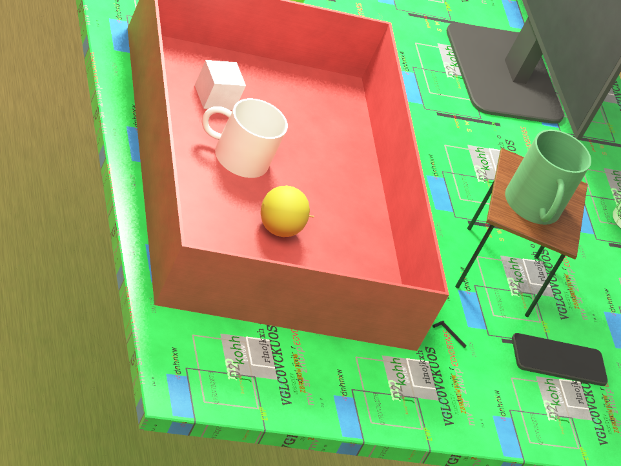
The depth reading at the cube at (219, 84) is 3.84 metres.
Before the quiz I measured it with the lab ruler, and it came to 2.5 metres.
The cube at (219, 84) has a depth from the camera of 2.5 metres.
